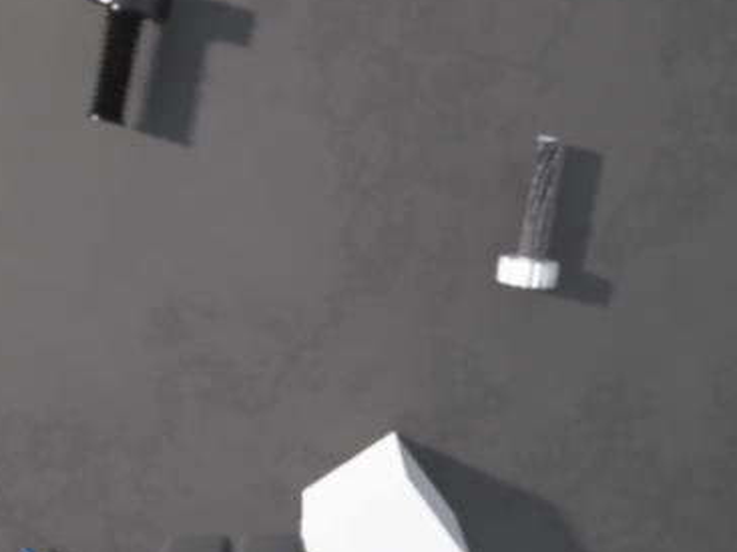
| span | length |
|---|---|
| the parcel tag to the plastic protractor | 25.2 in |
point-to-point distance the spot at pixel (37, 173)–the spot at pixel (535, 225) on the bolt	4.9 in
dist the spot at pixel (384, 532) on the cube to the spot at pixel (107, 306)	3.6 in
